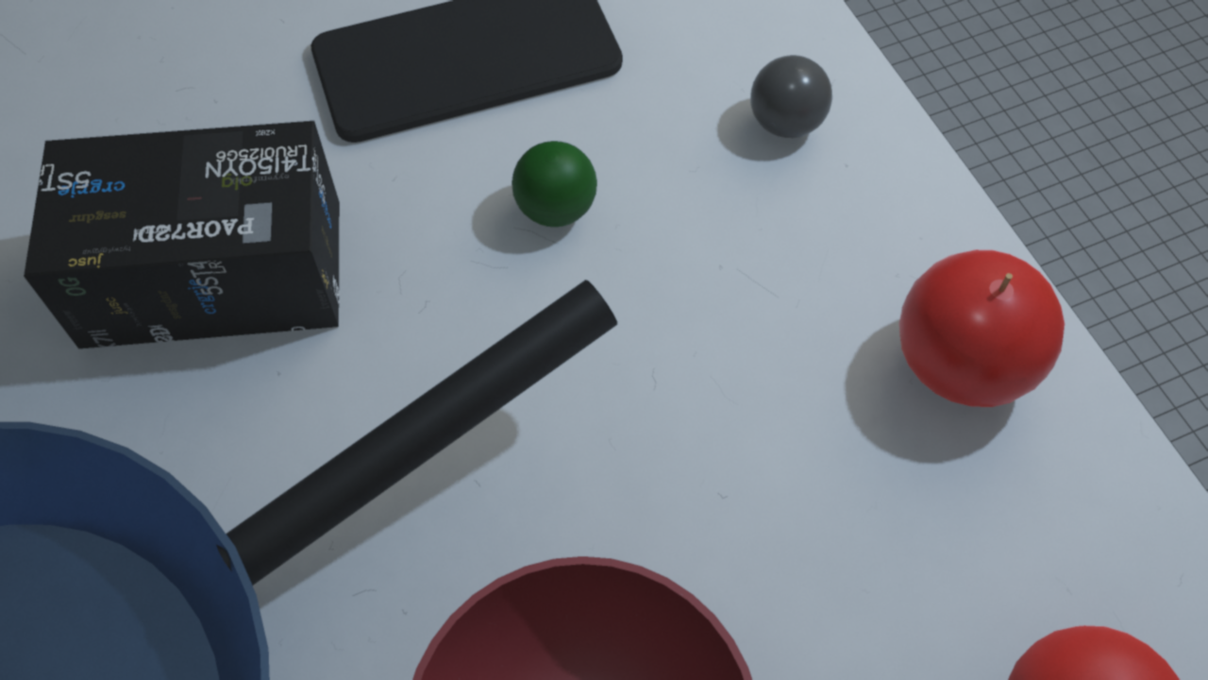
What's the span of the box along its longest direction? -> 12.8 centimeters
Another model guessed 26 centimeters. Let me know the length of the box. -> 12.8 centimeters
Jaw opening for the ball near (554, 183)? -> 3.9 centimeters
